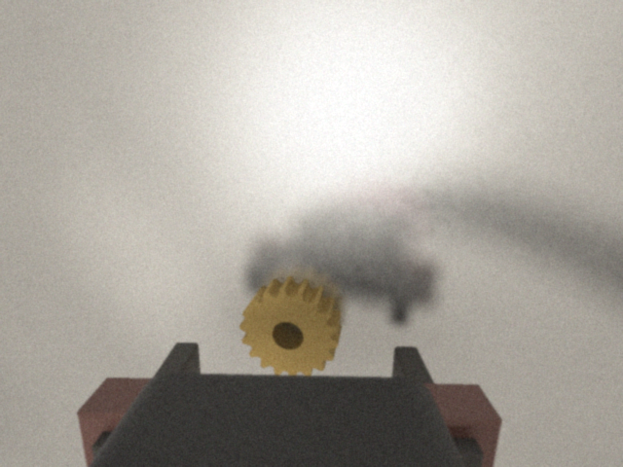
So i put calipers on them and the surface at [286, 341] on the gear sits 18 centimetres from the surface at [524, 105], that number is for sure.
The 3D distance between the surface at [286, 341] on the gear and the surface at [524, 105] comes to 18 centimetres.
